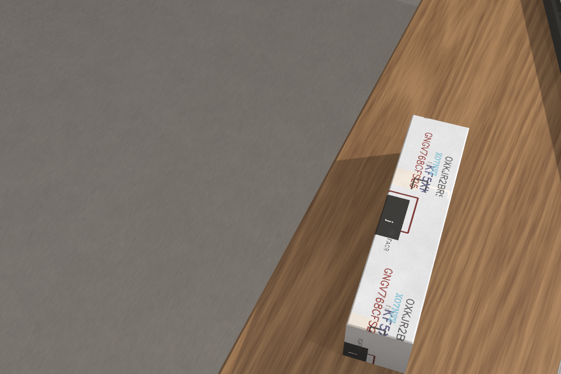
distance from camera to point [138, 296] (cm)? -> Point [138, 296] has a depth from the camera of 161.3 centimeters.
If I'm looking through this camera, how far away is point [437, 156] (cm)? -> In camera coordinates, point [437, 156] has a depth of 57.1 centimeters.
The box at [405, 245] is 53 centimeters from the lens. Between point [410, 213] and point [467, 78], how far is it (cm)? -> Going straight from point [467, 78] to point [410, 213] covers 17.9 centimeters.
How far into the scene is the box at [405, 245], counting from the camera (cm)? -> The box at [405, 245] has a depth from the camera of 53 centimeters.
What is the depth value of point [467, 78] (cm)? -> Along the camera's viewing axis, point [467, 78] is 67.4 centimeters out.
